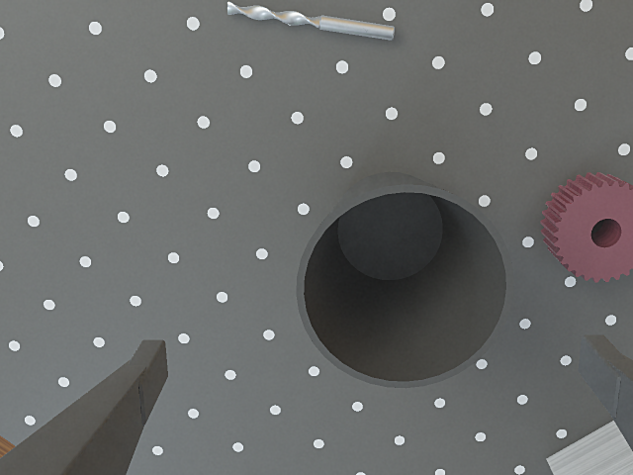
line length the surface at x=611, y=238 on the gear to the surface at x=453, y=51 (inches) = 5
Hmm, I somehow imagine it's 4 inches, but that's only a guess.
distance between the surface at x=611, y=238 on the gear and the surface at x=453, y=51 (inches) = 5
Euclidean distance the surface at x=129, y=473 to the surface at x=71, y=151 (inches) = 7
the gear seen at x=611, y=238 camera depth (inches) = 13
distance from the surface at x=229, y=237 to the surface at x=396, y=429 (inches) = 6
